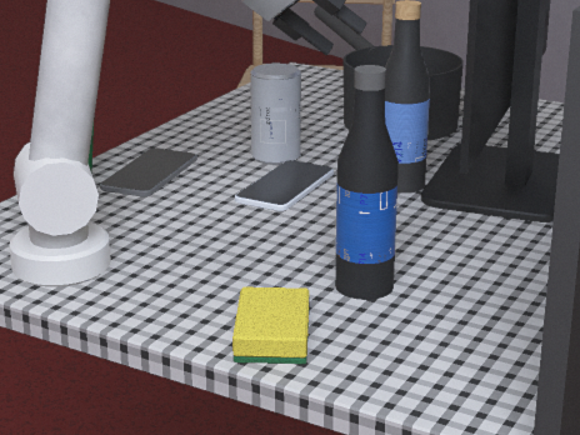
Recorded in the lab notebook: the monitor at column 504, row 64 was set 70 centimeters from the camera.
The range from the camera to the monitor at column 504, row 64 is 70 centimeters.
